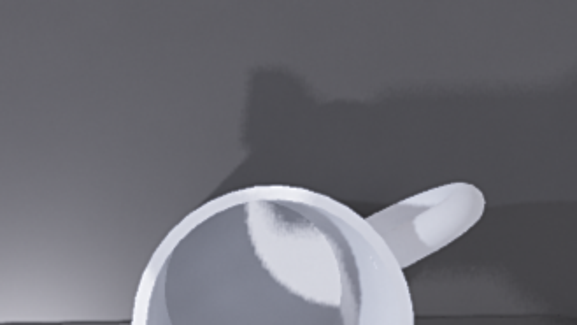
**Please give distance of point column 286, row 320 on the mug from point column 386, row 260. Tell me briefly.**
~8.3 cm

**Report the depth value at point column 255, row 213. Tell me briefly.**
Point column 255, row 213 sits about 25 cm away.

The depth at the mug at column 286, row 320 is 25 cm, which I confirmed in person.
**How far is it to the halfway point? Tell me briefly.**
Going by the figure you gave, it's 12.5 cm.

